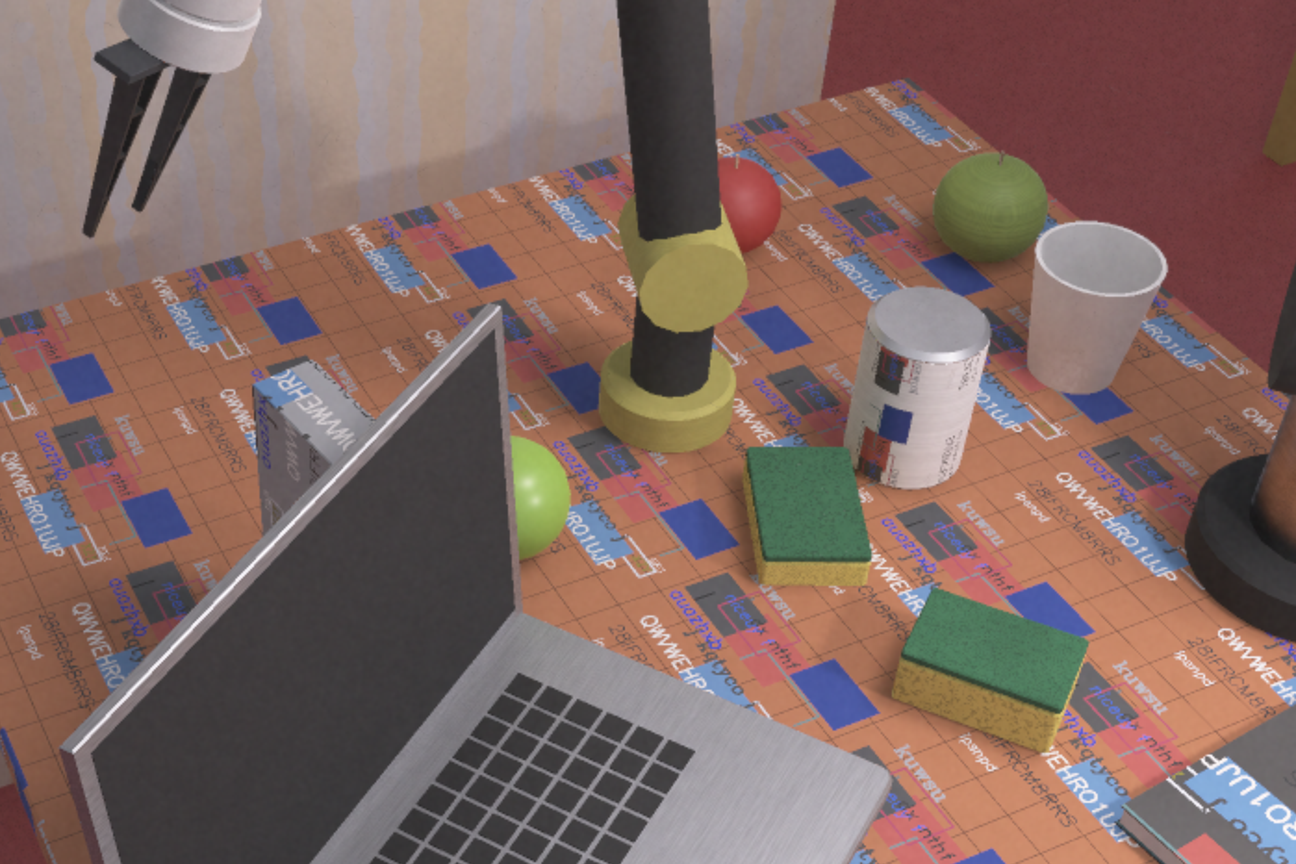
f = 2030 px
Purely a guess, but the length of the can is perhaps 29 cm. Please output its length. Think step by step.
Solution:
Depth ≈ 125.8 cm
Edge pixels: (893, 486), (937, 289)
Size in pixels = √((937 - 893)² + (486 - 289)²) = 202 px
True size = depth · size in pixels / focal length = 125.8 · 202 / 2030 = 12.5 cm
